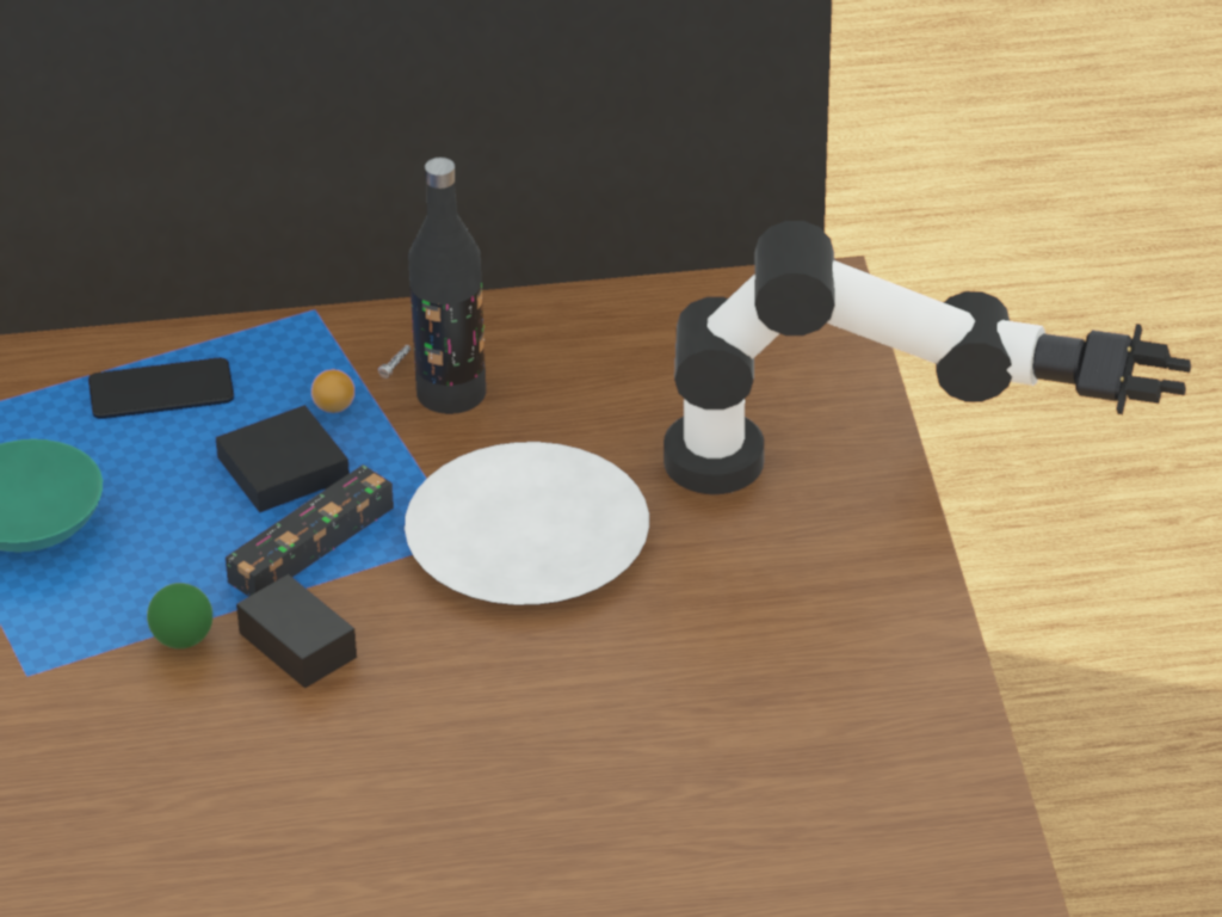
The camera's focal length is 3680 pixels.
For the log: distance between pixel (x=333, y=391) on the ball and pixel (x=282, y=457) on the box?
0.4 feet
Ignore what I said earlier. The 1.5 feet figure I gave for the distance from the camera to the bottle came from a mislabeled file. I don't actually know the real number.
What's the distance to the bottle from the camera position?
12.7 feet
